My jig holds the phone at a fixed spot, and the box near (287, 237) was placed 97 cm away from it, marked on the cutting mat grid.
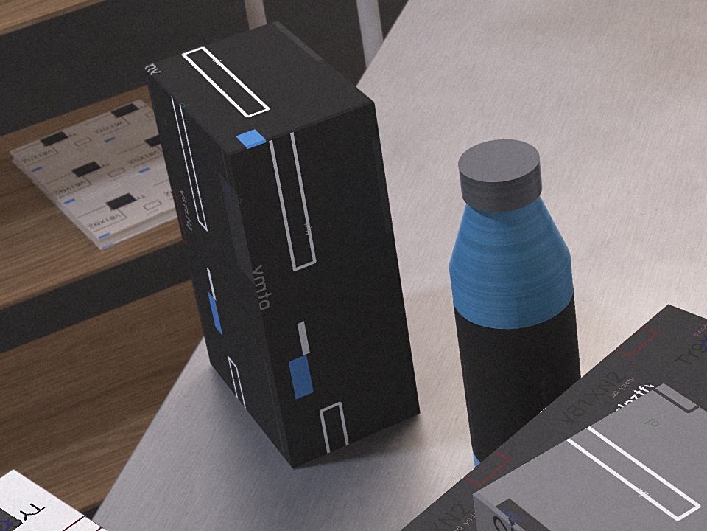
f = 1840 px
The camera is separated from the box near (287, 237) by 97 cm.
